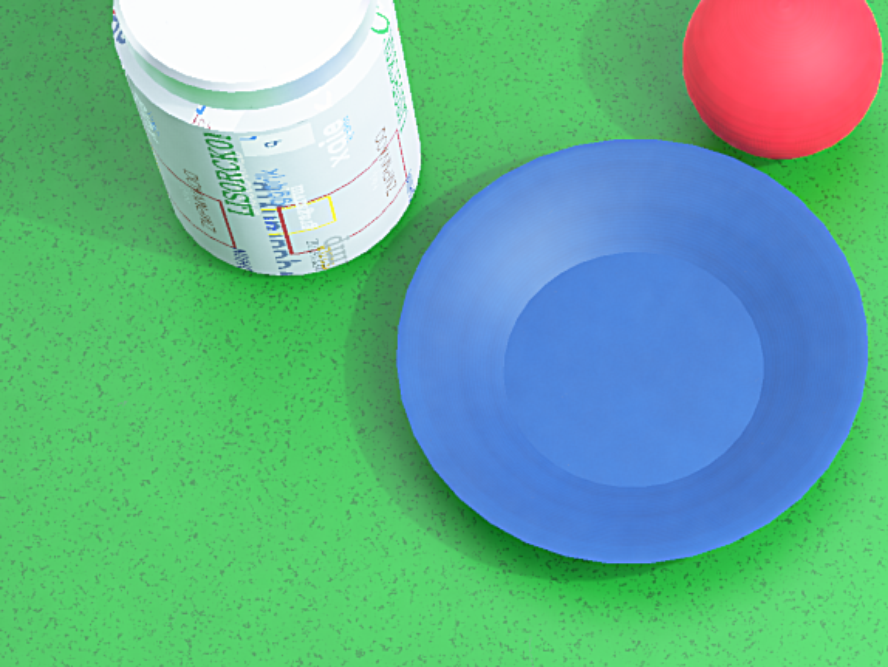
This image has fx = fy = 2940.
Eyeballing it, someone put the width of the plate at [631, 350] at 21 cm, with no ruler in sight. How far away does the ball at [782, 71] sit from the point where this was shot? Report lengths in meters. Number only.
0.948

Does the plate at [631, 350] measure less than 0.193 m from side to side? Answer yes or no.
yes

